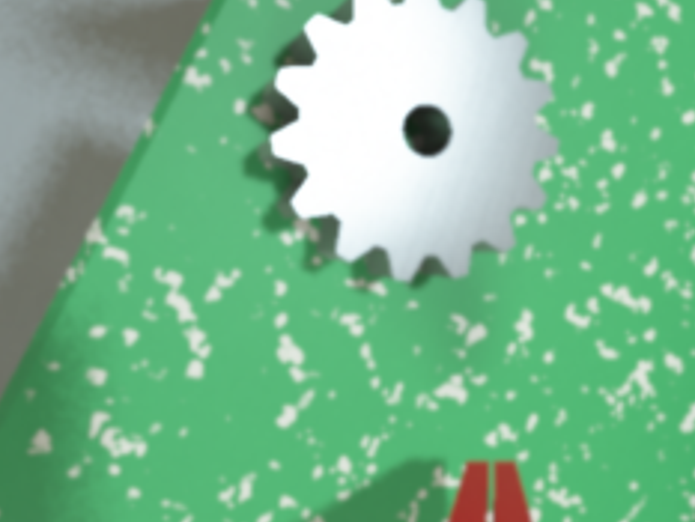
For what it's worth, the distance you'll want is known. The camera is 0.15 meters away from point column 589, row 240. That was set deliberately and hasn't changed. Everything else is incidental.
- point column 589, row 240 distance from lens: 0.15 meters.
